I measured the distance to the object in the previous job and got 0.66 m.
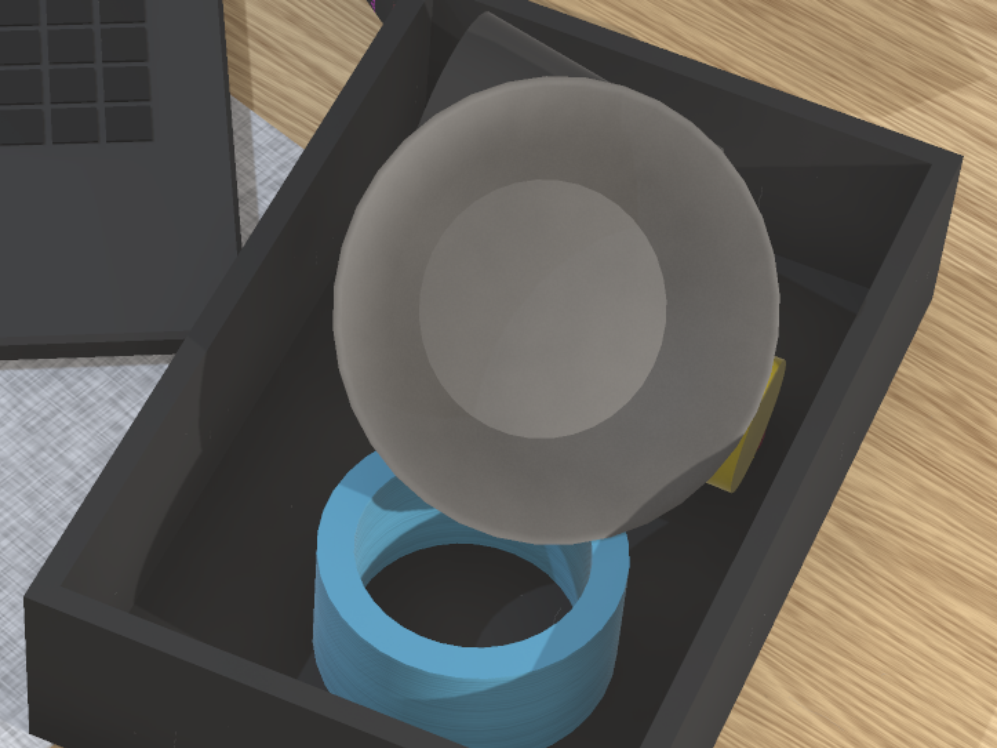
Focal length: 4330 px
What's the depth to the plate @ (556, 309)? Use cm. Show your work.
Real size ≈ 14.7 cm
Endpoints: (334, 309), (778, 309)
Size in the image = 778 - 334 = 444 px
Distance = focal length * real size / size in the image = 4330 * 14.7 / 444 = 143.4 cm
